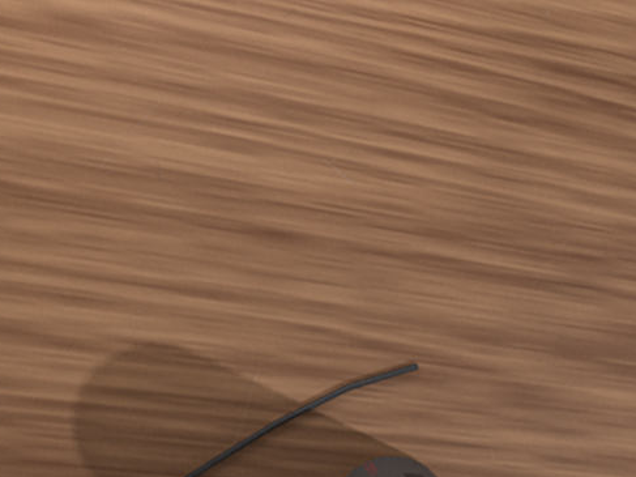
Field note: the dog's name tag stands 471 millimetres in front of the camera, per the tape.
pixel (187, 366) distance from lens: 286 millimetres
